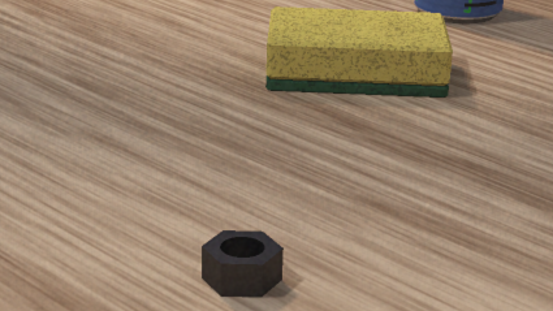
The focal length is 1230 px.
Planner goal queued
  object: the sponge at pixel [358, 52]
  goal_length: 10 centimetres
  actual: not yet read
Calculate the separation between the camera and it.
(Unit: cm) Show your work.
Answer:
True size ≈ 9.1 cm
Edges: (267, 48), (451, 55)
Apparent size = √((451 - 267)² + (55 - 48)²) = 184 px
Distance = focal length · true size / apparent size = 1230 · 9.1 / 184 = 60.8 cm
